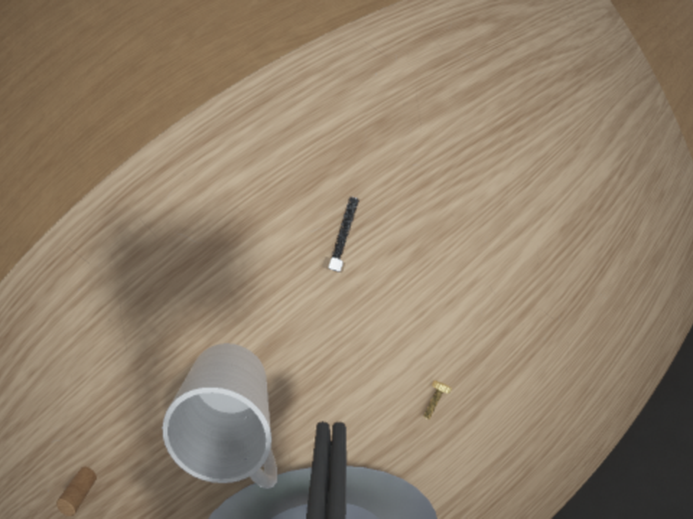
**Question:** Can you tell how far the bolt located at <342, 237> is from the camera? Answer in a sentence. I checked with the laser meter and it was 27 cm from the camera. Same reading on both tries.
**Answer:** The stated value is 27 cm.

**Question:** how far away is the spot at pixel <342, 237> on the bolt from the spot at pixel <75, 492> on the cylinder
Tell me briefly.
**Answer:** Straight line: 29 cm.

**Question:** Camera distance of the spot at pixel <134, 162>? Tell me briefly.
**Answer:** 24 cm.

